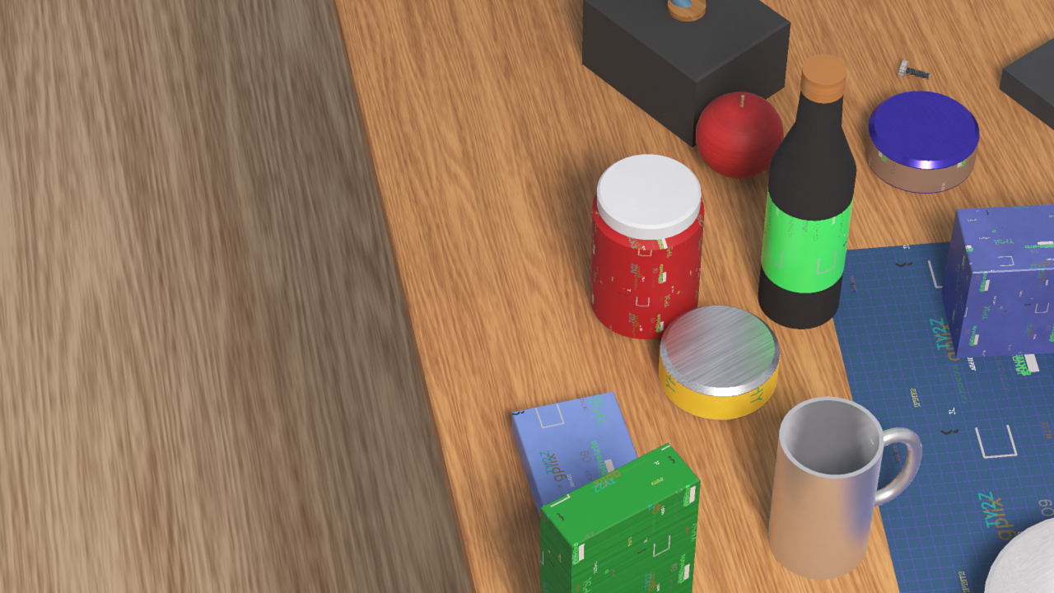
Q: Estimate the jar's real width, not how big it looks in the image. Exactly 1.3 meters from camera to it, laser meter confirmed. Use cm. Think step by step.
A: Distance from the camera ~ 130.0 cm, as given
Opposite edges: (591, 245), (701, 248)
Apparent size = sqrt((701 - 591)**2 + (248 - 245)**2) = 110 px
Focal length ~ 2540 px
Actual size = distance from the camera * apparent size / focal length = 130.0 * 110 / 2540 = 5.6 cm
